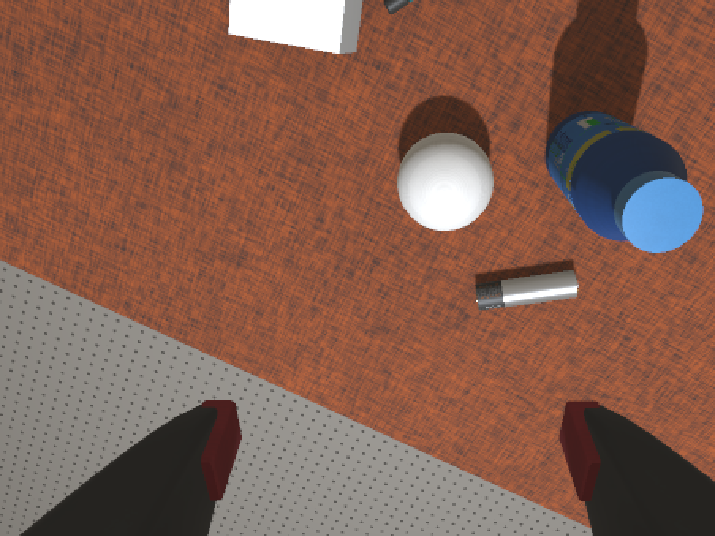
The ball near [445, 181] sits 316 mm from the camera.
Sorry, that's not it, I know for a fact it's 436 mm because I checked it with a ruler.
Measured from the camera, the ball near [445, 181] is 436 mm away.
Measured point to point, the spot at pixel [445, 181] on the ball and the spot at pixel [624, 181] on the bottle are 142 mm apart.
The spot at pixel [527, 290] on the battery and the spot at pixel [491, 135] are 140 mm apart.
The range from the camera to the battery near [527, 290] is 512 mm.
